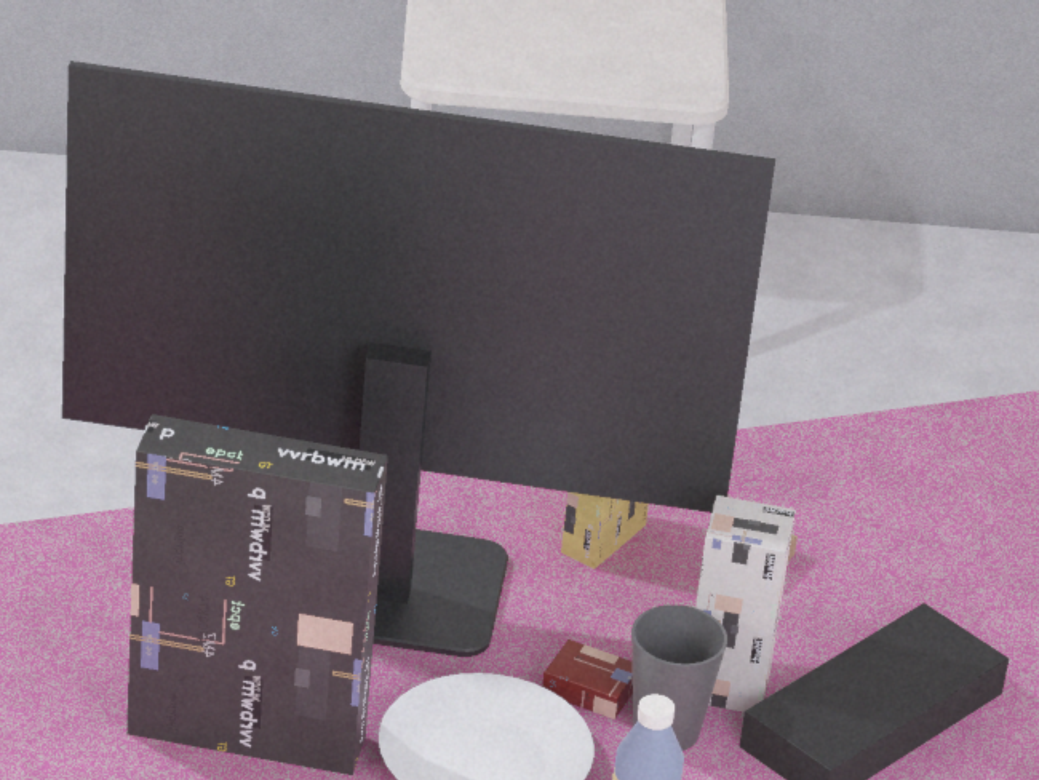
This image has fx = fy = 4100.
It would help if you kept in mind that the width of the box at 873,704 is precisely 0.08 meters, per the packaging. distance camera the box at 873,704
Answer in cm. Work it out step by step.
Physical size ≈ 8.0 cm (given)
Opposite edges: (842, 652), (906, 753)
Apparent size = sqrt((906 - 842)^2 + (753 - 652)^2) = 120 px
Depth = focal length * physical size / apparent size = 4100 * 8.0 / 120 = 273.3 cm
